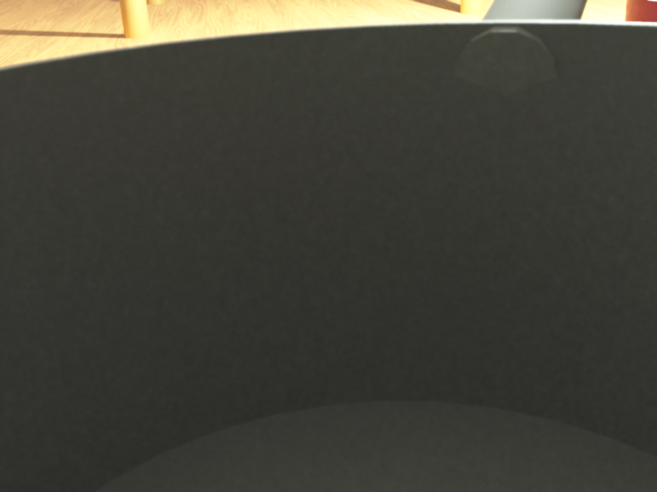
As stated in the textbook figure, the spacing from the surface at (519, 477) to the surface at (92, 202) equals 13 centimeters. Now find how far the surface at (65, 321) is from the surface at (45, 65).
about 6.2 centimeters

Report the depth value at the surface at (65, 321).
about 20.6 centimeters

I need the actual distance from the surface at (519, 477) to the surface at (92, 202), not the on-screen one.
13 centimeters

